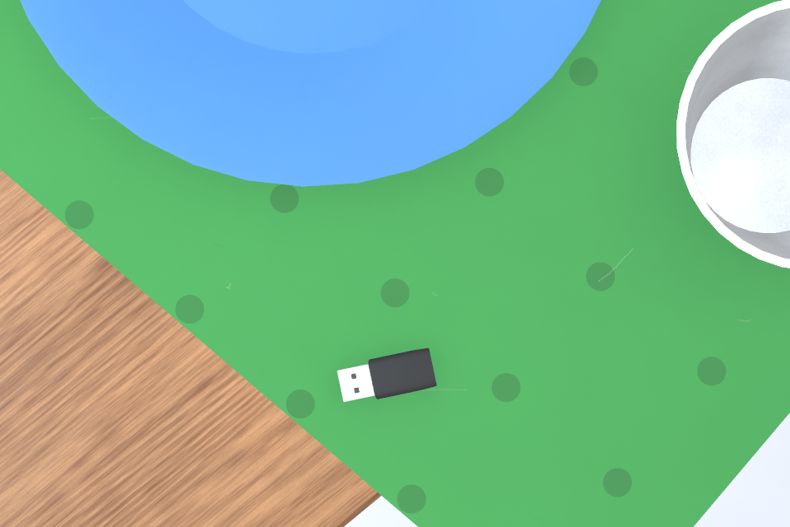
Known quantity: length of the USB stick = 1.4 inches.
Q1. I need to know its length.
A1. It's 1.4 inches long.

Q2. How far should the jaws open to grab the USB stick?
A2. 0.6 inches

